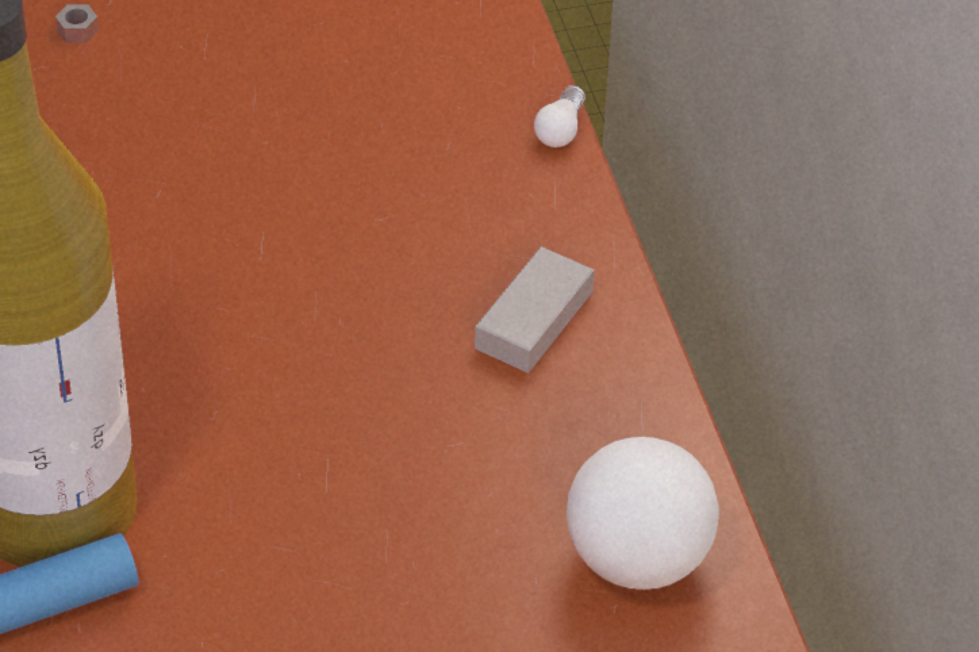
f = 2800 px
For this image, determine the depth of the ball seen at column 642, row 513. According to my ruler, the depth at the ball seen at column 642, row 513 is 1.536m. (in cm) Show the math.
Depth ≈ 153.6 cm (given)
No estimate is needed, so the answer is 153.6 cm.
